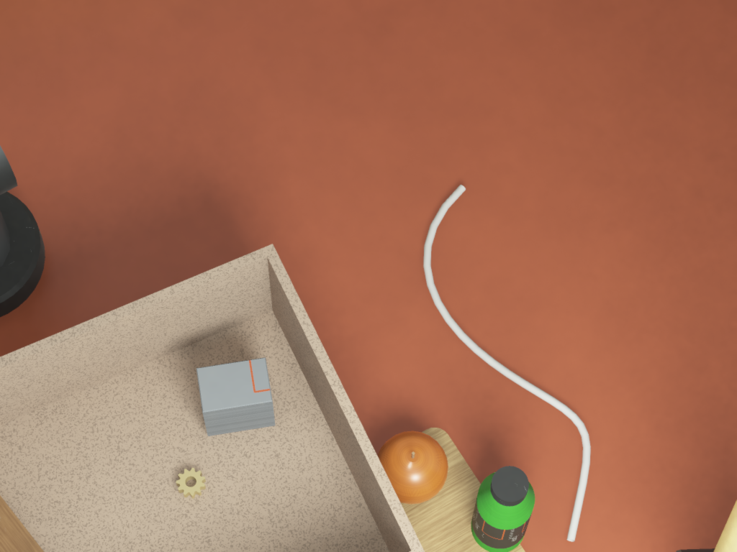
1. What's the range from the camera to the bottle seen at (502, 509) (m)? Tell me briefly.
Close to 1.44 m.
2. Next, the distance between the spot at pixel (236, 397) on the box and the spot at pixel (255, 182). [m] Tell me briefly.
Just about 0.25 m.
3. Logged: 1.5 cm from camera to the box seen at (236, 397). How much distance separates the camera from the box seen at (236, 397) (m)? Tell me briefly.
That 1.5 cm doesn't fit this picture. I'd estimate 1.51 m.
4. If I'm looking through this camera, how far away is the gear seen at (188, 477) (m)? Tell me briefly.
Maybe 1.54 m.
